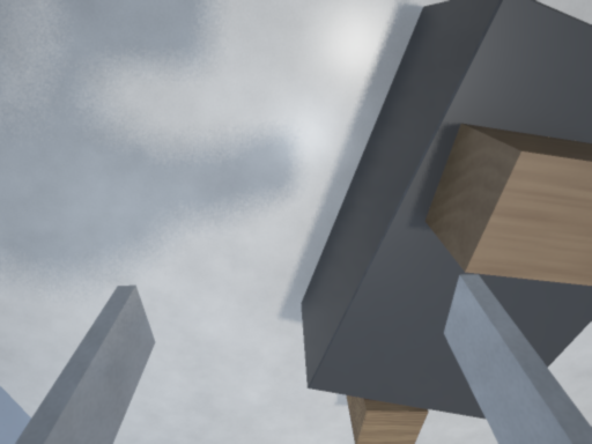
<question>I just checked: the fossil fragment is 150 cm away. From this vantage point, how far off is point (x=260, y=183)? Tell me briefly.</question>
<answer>Depth: 22.4 cm.</answer>
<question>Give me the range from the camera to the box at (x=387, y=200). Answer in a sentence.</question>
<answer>It's 16.2 cm away.</answer>
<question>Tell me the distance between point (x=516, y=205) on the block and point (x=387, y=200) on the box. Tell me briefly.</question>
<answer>Estimated: 6 cm.</answer>
